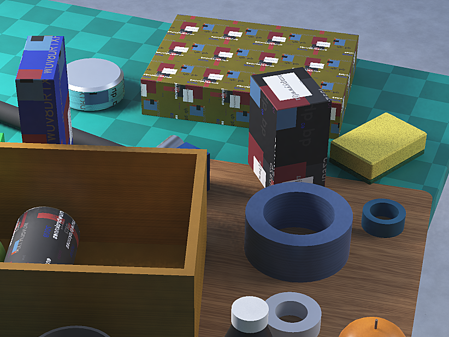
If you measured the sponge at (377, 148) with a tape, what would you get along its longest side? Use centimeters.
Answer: About 10.7 cm.
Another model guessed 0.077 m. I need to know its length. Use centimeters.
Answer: About 10.7 cm.
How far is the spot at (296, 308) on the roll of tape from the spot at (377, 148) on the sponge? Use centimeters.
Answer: About 28.3 cm.
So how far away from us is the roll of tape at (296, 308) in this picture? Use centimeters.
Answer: About 107.5 cm.
